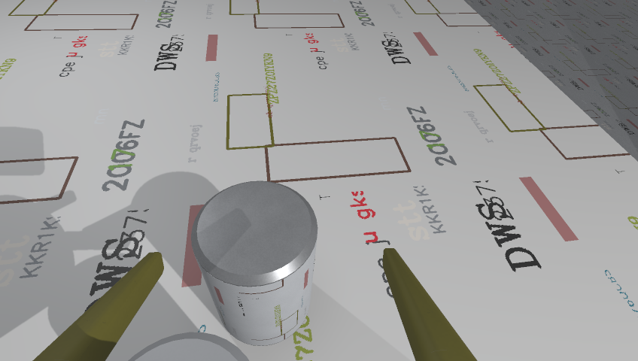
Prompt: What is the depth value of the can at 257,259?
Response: about 187 mm

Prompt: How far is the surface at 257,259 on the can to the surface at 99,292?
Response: about 178 mm

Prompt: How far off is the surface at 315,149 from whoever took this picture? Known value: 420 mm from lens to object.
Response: 420 mm

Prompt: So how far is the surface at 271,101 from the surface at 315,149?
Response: about 112 mm

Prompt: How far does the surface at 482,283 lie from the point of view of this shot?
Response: about 314 mm

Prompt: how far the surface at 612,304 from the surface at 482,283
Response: about 115 mm

